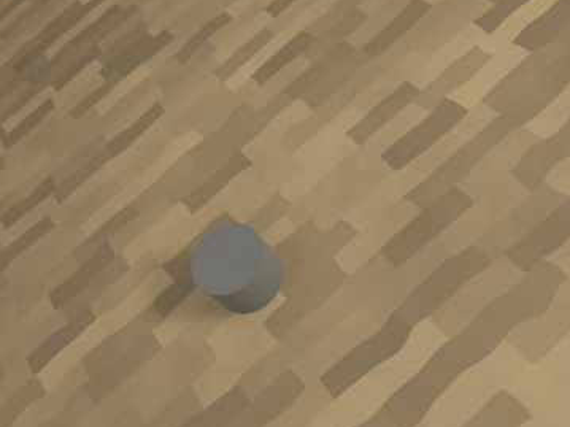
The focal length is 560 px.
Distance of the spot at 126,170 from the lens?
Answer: 0.29 m.
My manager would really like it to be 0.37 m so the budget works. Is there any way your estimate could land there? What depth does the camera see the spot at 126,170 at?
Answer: 0.29 m.
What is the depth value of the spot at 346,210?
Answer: 0.229 m.
